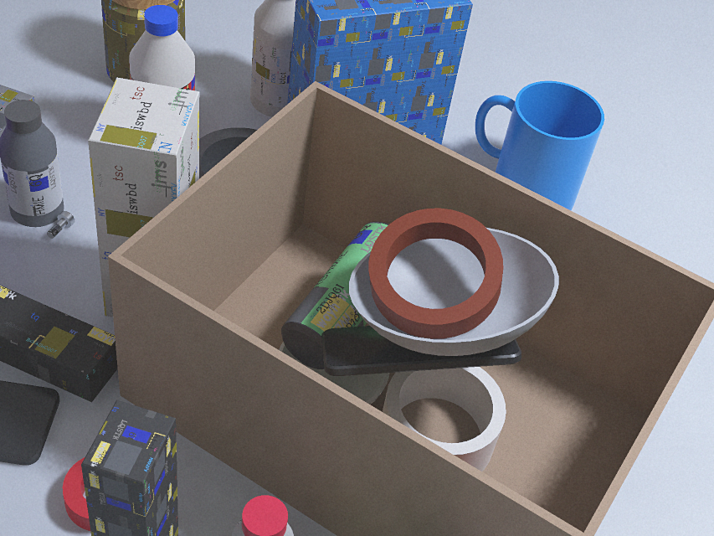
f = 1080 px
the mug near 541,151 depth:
102 centimeters
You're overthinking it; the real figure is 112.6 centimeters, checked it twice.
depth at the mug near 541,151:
112.6 centimeters
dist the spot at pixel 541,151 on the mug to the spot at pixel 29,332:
54.1 centimeters
